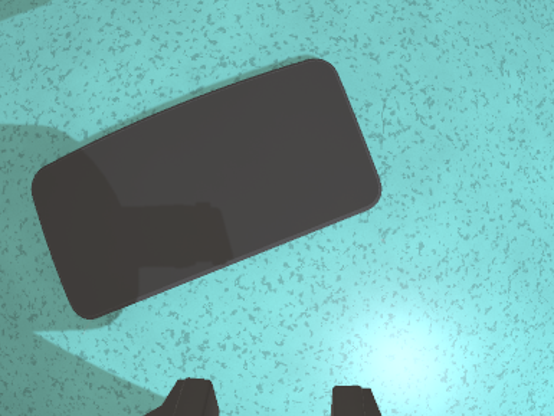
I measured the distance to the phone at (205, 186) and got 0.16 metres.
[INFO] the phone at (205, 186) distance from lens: 0.16 metres
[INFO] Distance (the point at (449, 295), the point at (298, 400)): 0.09 metres
